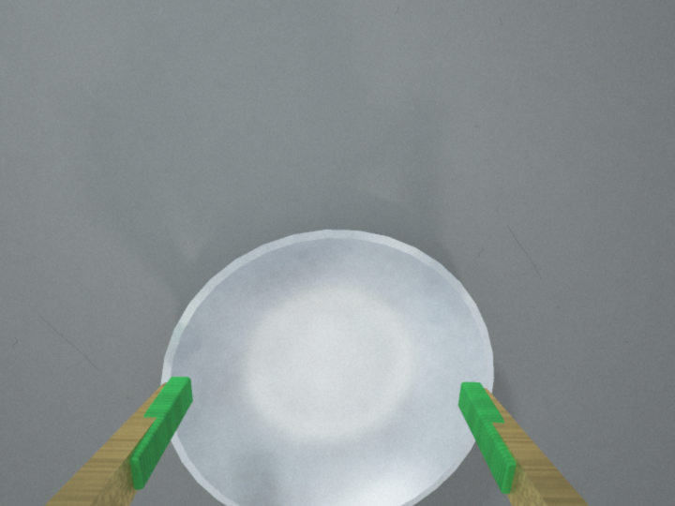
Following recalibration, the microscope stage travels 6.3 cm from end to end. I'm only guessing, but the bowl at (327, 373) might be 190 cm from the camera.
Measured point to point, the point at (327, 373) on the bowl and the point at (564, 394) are 12.3 cm apart.
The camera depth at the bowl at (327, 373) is 15.7 cm.
